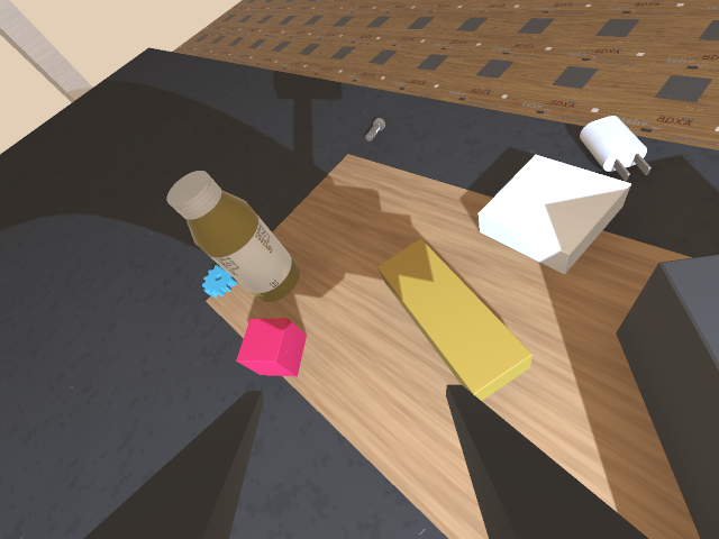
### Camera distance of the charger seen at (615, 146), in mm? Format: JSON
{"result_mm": 245}

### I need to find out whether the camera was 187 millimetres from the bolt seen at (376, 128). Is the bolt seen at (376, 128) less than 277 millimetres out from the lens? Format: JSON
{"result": false}

